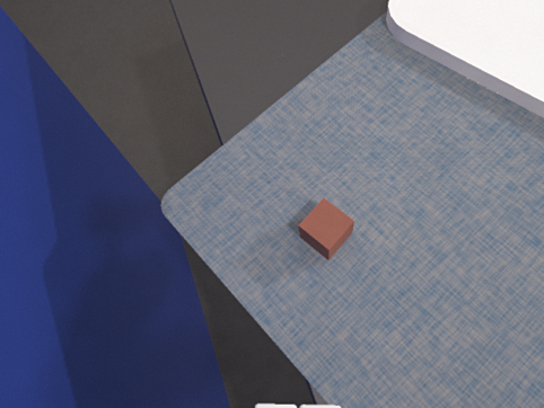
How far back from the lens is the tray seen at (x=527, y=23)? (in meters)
Looks like 0.414m.
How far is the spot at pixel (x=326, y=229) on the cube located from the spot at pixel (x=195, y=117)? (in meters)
About 1.141m.
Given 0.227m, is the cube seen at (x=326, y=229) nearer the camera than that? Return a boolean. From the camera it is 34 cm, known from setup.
false
